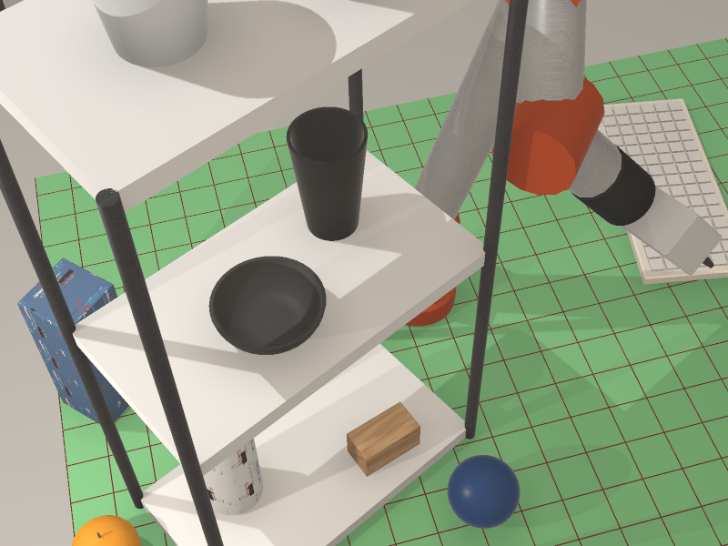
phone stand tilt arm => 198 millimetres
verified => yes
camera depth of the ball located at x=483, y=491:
1056 millimetres
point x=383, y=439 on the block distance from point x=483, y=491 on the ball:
119 millimetres
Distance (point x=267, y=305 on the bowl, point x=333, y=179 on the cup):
118 millimetres
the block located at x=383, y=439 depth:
1109 millimetres
